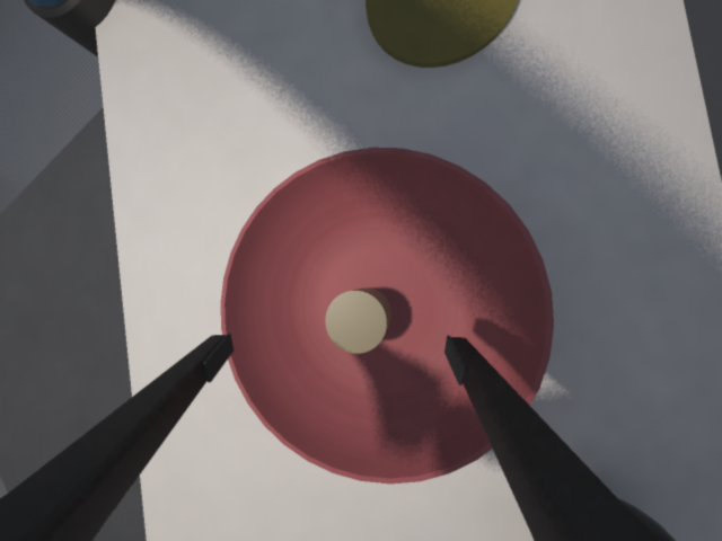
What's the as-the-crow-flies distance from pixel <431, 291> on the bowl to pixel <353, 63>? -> Around 173 millimetres.
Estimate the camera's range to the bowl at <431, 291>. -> Around 175 millimetres.
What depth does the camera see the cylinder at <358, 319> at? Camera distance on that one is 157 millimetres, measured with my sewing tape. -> 157 millimetres.
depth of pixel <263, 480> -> Around 211 millimetres.
